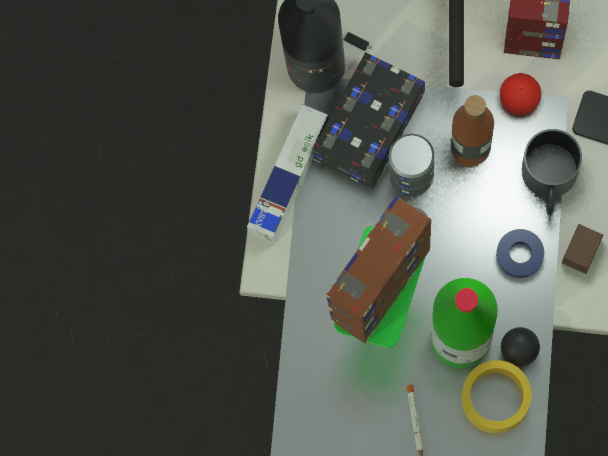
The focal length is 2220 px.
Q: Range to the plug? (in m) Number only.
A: 3.34
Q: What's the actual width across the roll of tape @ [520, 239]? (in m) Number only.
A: 0.07
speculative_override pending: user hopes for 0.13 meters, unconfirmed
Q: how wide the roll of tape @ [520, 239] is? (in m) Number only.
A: 0.07
